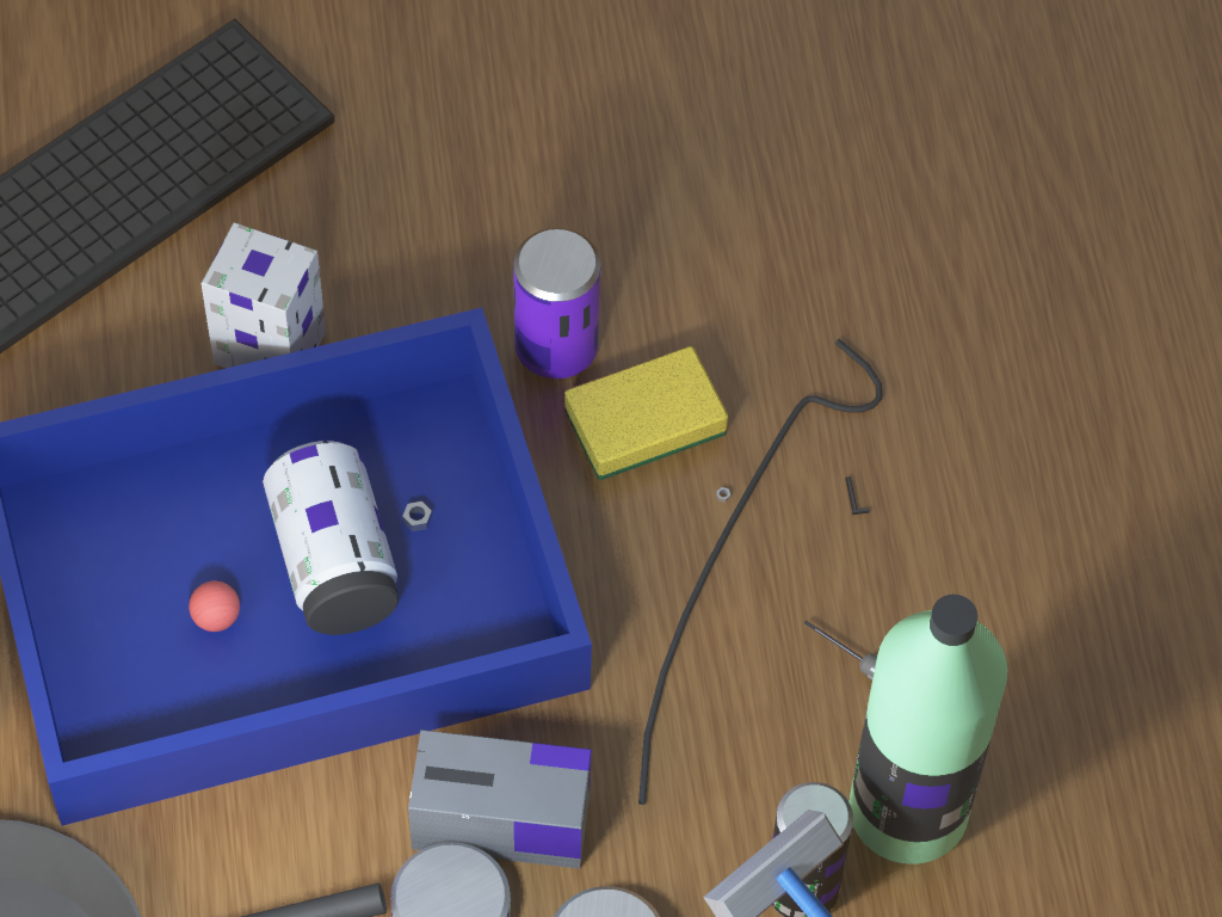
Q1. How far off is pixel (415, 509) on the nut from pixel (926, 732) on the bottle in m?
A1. Looks like 0.5 meters.

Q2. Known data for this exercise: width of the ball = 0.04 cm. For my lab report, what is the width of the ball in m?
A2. That 0.04 cm doesn't fit this picture. I'd estimate 0.04 meters.

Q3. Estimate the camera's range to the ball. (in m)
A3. The depth is 2.49 meters.

